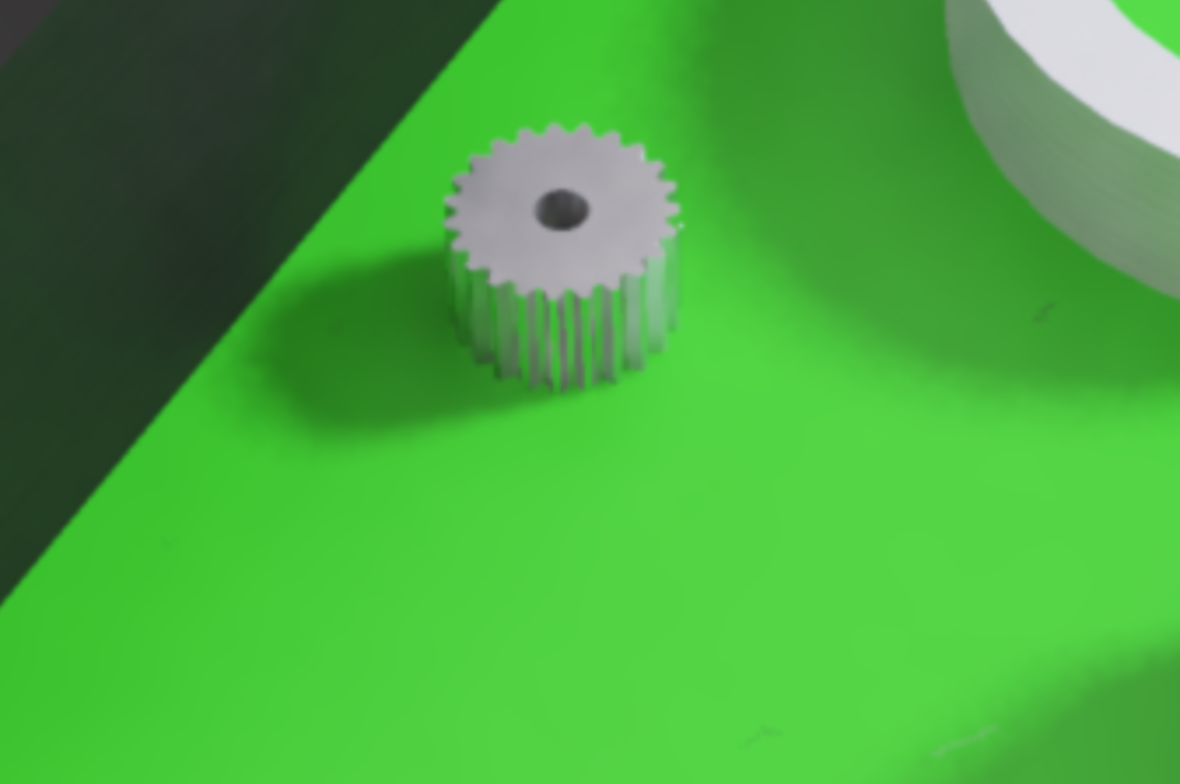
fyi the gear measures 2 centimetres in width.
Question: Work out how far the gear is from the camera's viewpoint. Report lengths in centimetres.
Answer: 48 centimetres

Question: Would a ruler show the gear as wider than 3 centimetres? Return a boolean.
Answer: false

